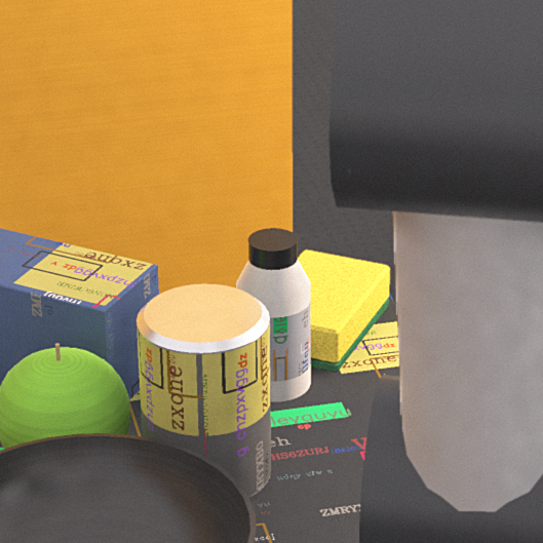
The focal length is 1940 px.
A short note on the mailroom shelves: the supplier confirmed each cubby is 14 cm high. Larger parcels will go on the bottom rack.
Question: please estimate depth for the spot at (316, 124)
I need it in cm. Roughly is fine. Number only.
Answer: 381

